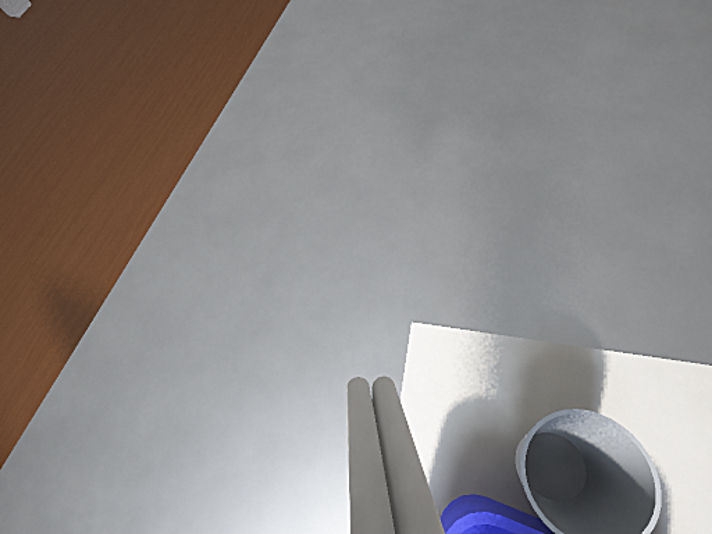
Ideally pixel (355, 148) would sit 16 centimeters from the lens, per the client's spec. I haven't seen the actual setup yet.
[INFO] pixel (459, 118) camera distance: 49 centimeters
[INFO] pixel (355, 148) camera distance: 51 centimeters
